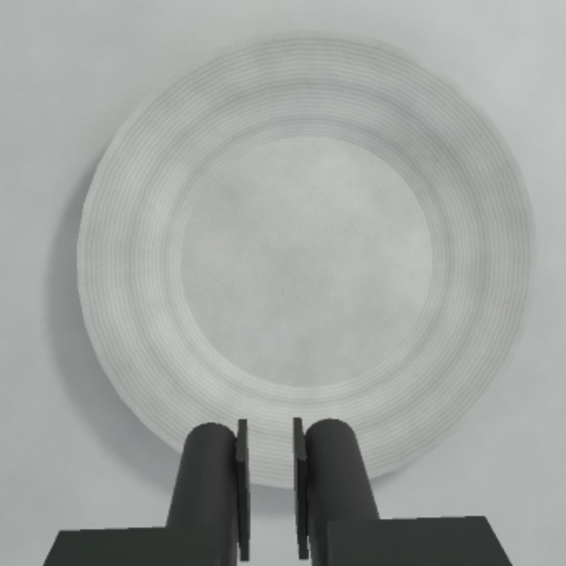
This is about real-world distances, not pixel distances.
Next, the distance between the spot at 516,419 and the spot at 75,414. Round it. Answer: 0.23 meters
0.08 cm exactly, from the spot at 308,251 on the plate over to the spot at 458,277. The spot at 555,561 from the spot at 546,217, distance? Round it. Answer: 0.19 meters
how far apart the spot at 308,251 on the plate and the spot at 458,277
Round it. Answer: 0.08 cm can't be right. It looks like about 0.08 meters.
